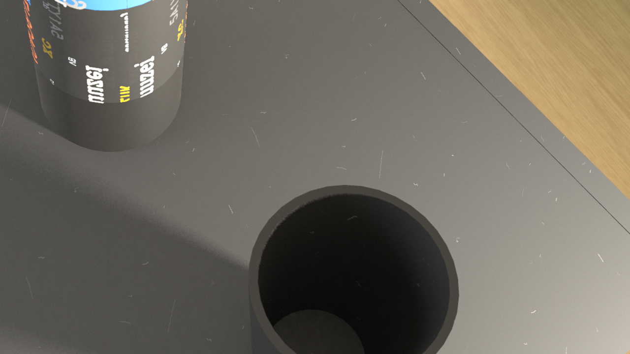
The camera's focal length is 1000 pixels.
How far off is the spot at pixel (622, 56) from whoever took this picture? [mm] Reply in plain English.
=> The distance between the lens and the spot at pixel (622, 56) is 1844 millimeters.
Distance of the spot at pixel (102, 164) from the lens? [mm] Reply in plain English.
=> The distance from the camera to the spot at pixel (102, 164) is 417 millimeters.
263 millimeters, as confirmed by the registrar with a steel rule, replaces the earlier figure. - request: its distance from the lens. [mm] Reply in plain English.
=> The scene depth at the spot at pixel (102, 164) is 263 millimeters.
